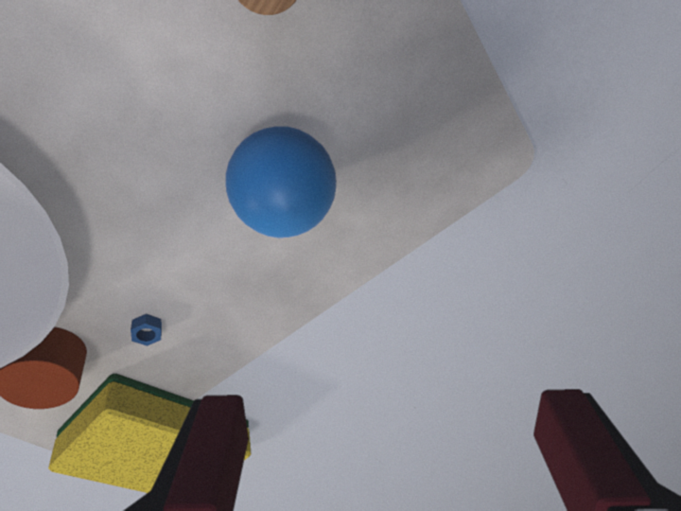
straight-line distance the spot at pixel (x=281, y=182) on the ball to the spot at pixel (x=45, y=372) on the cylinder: 17.3 centimeters
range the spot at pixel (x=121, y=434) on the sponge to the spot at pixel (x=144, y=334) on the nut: 6.6 centimeters
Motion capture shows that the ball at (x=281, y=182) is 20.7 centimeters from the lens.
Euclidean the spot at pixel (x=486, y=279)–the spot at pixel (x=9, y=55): 28.1 centimeters
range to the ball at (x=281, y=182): 20.7 centimeters
